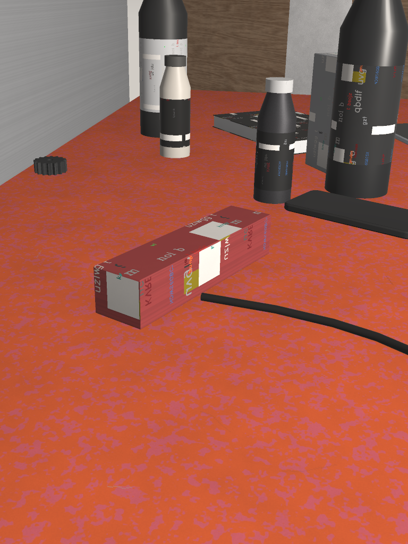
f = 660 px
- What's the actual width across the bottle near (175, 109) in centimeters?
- That'd be about 4.2 centimeters.
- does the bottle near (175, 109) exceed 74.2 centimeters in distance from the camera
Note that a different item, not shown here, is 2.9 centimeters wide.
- Yes
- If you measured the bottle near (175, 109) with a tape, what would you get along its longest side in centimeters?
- My estimate is 13.9 centimeters.
